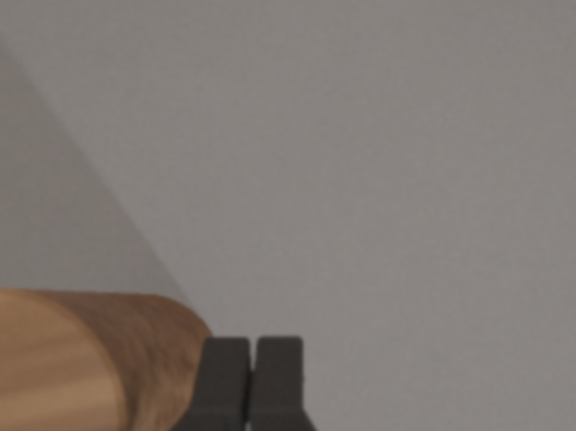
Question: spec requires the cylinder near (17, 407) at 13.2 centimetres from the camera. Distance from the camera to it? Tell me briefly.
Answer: The camera depth at the cylinder near (17, 407) is 10.1 centimetres.

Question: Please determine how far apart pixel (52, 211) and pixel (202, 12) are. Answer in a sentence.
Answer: The vector from pixel (52, 211) to pixel (202, 12) has a length of 6.2 centimetres.

